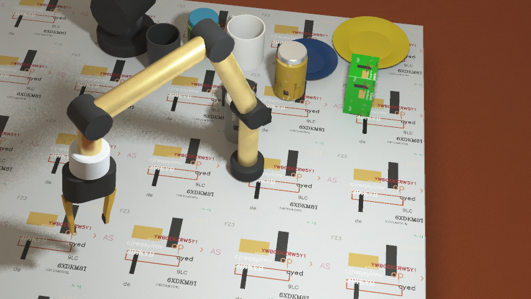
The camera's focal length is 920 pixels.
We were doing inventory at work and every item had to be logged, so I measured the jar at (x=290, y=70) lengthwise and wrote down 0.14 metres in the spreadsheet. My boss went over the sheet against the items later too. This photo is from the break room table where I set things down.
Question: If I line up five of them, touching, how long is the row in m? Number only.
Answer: 0.7

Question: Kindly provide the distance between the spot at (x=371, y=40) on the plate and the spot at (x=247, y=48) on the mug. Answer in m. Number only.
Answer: 0.34

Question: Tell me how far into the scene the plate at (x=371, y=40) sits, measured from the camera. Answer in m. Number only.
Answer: 2.29

